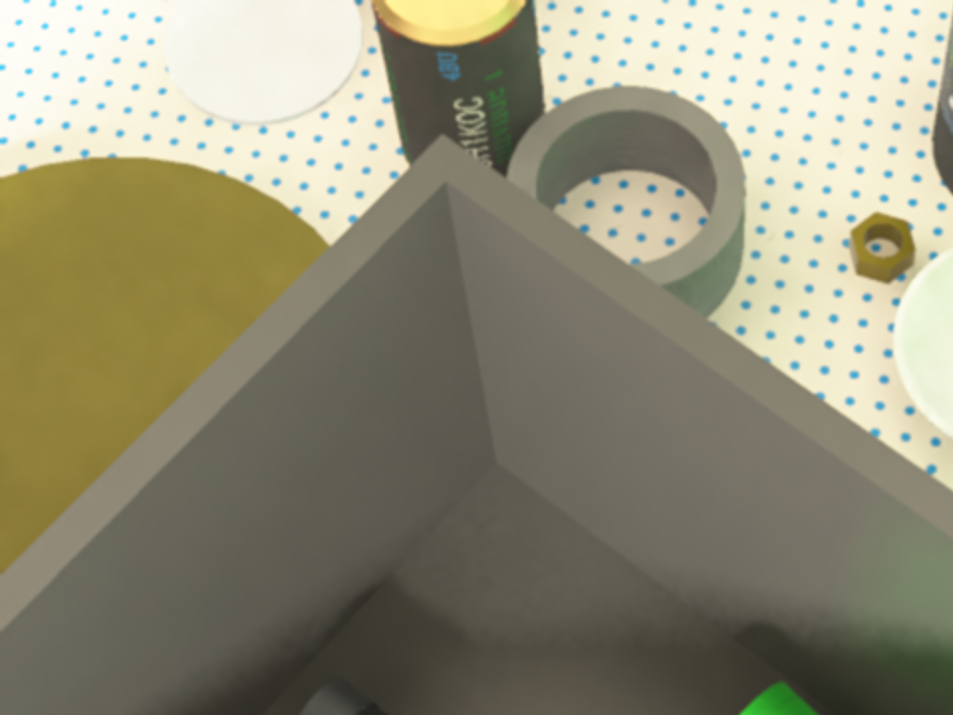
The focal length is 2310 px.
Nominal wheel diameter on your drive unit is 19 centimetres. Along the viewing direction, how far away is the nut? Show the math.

True size ≈ 2.8 cm
Edges: (850, 238), (913, 256)
Size in pixels = √((913 − 850)² + (256 − 238)²) = 66 px
Distance from the camera = focal length × true size / size in pixels = 2310 × 2.8 / 66 = 98.0 cm
